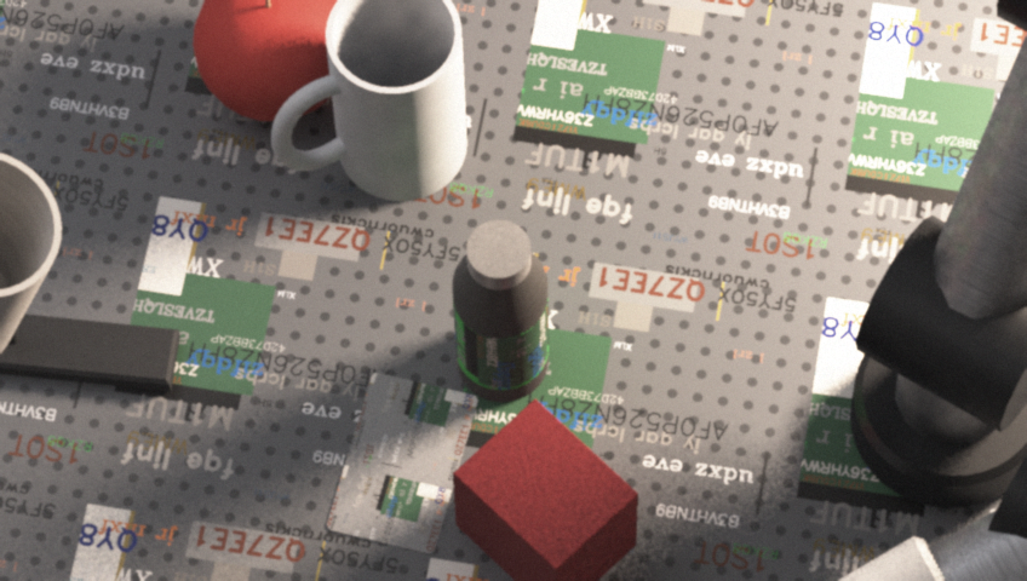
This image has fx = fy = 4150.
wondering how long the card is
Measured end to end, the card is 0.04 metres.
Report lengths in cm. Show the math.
Actual size ~ 4.0 cm (your figure)
So the length is 4.0 cm.
